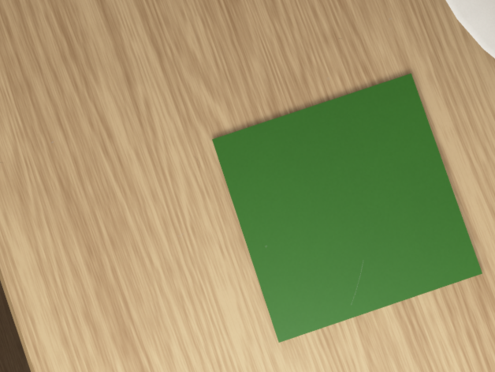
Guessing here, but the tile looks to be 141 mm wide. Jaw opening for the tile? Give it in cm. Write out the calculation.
Distance from the camera: about 57.6 cm
Opposite edges: (245, 241), (446, 173)
Size in the image = sqrt((446 - 245)^2 + (241 - 173)^2) = 212 px
Focal length: about 1300 px
Actual size = distance from the camera * size in the image / focal length = 57.6 * 212 / 1300 = 9.4 cm
